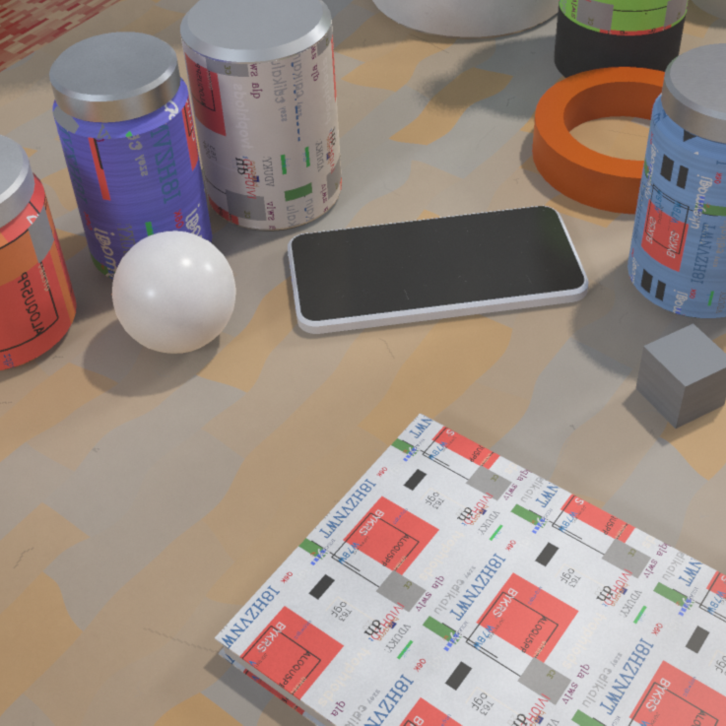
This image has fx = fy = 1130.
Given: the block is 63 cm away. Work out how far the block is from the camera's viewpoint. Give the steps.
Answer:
Distance: about 63.0 cm (from the question)
No estimate is needed, so the answer is 63.0 cm.
